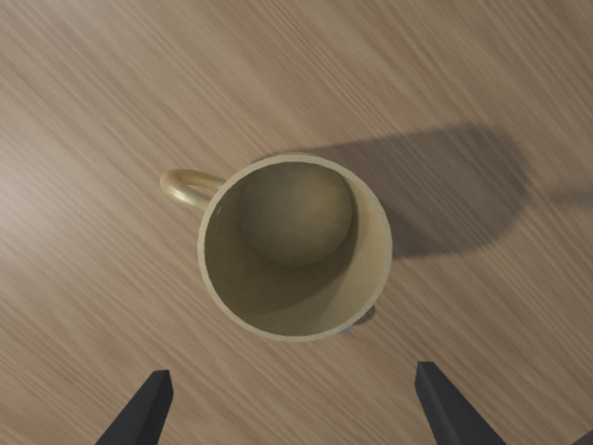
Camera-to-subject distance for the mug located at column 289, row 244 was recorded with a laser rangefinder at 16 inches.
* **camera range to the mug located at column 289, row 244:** 16 inches
